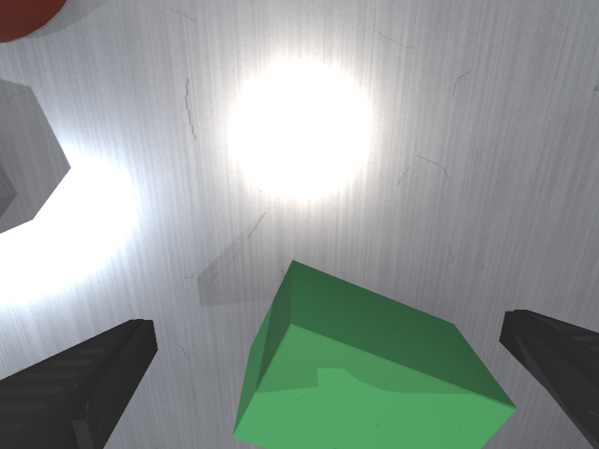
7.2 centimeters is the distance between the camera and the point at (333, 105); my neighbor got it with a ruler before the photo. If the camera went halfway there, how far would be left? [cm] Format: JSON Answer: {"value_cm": 3.6}
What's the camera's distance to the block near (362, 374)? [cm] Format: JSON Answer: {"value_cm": 6.2}
